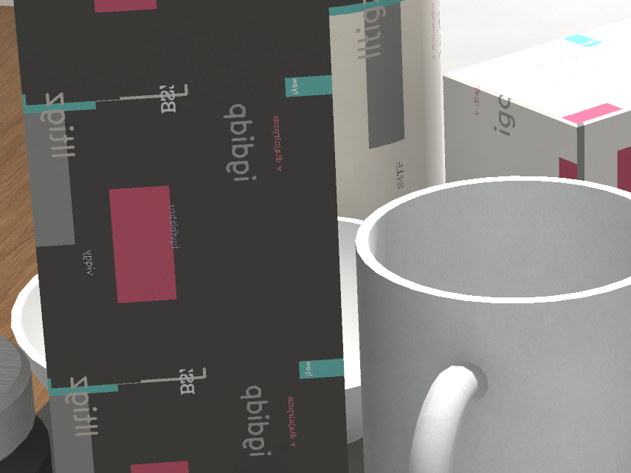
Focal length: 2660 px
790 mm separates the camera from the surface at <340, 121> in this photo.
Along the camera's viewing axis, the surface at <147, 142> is 449 mm out.
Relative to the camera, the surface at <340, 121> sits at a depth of 790 mm.
